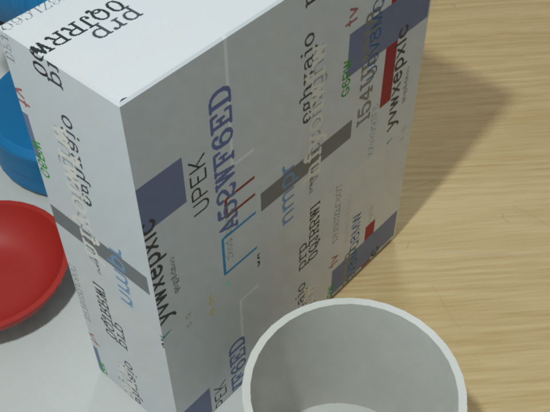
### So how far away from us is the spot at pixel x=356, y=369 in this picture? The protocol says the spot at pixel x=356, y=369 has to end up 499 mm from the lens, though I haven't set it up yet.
Approx. 363 mm

